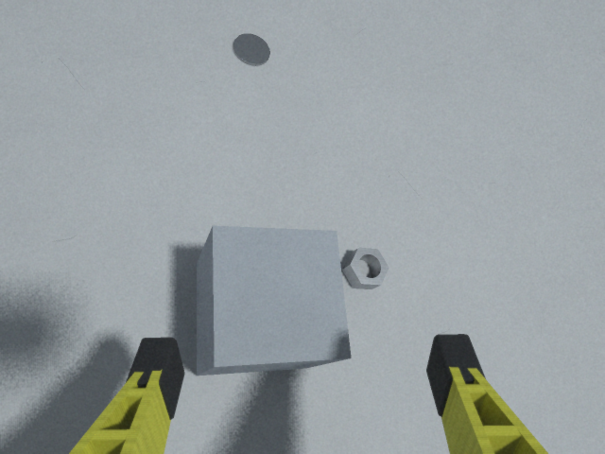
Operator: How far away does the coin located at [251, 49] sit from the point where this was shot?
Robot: The range from the camera to the coin located at [251, 49] is 26.4 centimeters.
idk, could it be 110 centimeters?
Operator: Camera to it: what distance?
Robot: The distance from the camera to the coin located at [251, 49] is 26.4 centimeters.
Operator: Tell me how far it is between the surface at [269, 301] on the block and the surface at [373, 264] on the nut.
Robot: The surface at [269, 301] on the block and the surface at [373, 264] on the nut are 8.9 centimeters apart.
